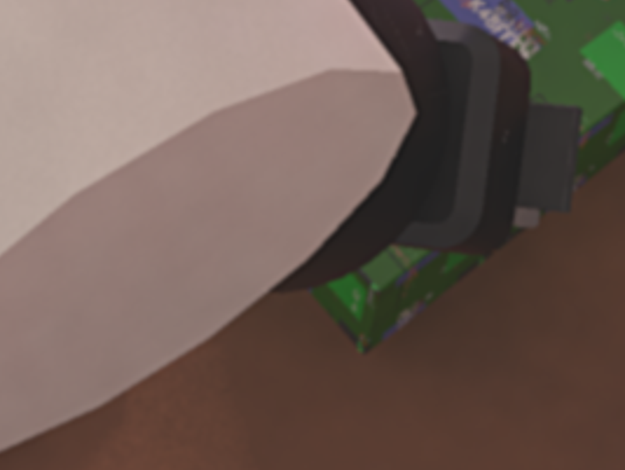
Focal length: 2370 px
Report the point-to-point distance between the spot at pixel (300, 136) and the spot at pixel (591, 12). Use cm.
47.7
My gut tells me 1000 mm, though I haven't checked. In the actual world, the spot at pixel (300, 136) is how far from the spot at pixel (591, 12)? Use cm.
47.7
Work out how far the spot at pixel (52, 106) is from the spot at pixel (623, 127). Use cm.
53
